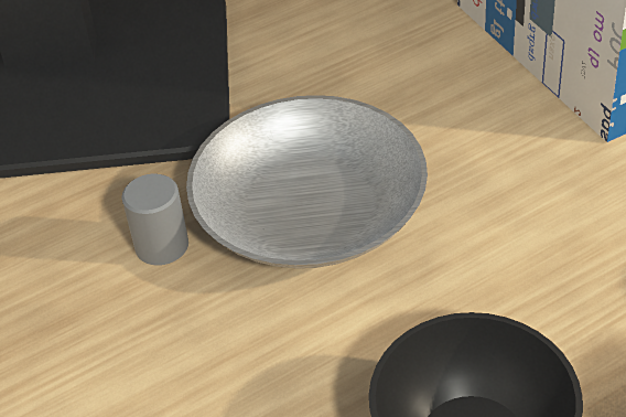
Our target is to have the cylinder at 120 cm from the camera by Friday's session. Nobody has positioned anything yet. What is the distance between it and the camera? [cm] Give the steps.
True size ≈ 2.7 cm
Edge pixels: (129, 226), (182, 212)
Apparent size = √((182 − 129)² + (226 − 212)²) = 55 px
Focal length ≈ 1190 px
Distance = focal length × true size ÷ apparent size = 1190 × 2.7 ÷ 55 = 58.4 cm
